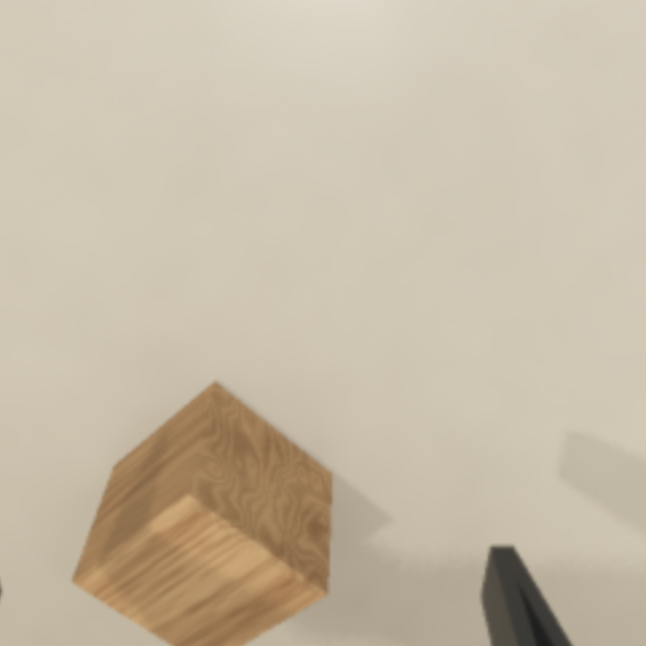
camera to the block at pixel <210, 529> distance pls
around 0.172 metres
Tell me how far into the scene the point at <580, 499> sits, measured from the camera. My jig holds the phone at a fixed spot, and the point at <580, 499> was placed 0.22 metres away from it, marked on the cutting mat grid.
0.22 metres
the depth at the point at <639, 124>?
around 0.165 metres
